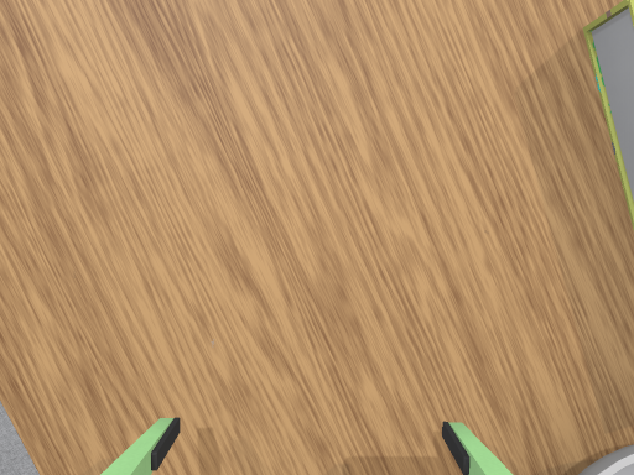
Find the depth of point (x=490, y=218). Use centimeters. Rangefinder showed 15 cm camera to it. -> 15 cm
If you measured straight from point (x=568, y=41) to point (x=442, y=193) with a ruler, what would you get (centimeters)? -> 7.5 cm
